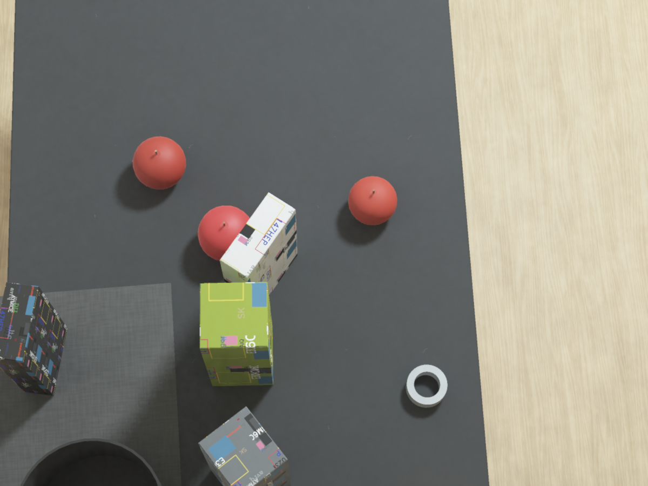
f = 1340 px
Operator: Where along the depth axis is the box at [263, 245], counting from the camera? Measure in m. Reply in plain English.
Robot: About 1.52 m from the camera.
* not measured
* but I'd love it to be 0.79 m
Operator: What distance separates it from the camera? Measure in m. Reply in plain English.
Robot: I'd say 1.52 m.
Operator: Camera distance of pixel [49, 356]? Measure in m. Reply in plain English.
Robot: The depth is 1.59 m.
